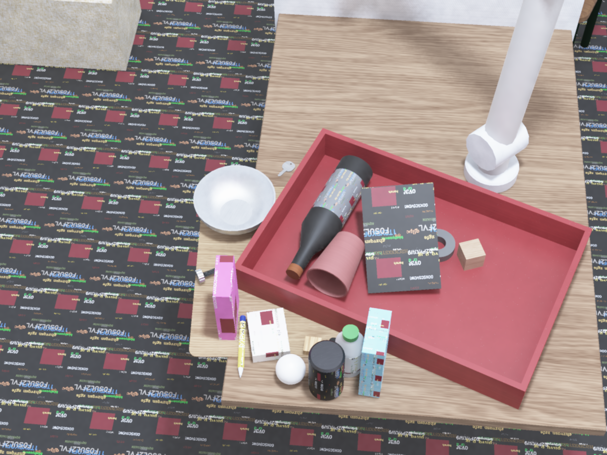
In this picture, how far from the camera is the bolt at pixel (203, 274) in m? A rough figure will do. 2 m
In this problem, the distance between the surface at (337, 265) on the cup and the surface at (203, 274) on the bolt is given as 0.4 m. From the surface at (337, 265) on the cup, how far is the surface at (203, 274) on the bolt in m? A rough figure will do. 0.4 m
